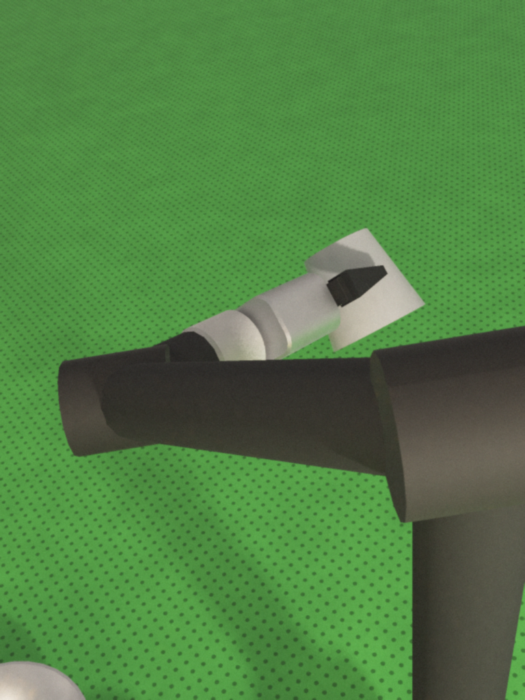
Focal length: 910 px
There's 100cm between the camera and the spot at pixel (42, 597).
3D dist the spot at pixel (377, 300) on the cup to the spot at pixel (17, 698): 53cm
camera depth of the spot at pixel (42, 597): 100cm
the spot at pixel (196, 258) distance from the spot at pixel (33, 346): 29cm
